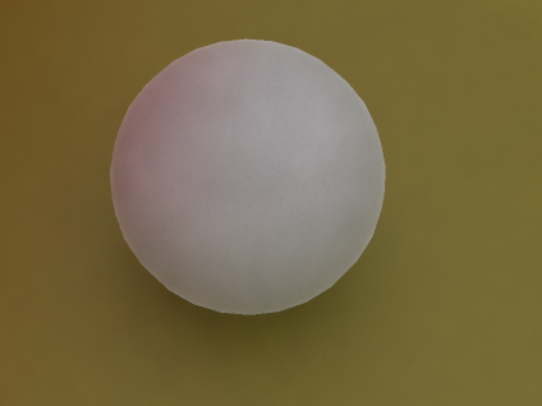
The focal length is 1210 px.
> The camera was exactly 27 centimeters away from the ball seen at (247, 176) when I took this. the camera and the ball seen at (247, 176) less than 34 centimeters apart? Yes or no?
Yes
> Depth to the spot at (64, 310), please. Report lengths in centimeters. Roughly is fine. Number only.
32
